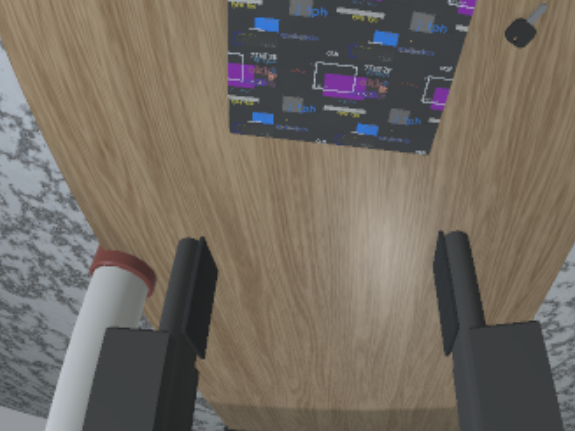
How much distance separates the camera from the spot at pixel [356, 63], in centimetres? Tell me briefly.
32.4 centimetres from the camera.
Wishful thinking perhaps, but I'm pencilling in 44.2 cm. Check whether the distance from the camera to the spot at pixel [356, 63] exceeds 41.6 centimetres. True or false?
False.
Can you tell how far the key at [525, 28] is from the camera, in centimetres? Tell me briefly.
I'd estimate 31.5 centimetres.
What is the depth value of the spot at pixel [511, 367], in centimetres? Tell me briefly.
9.6 centimetres.
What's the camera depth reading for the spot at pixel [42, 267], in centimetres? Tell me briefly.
Looks like 205 centimetres.
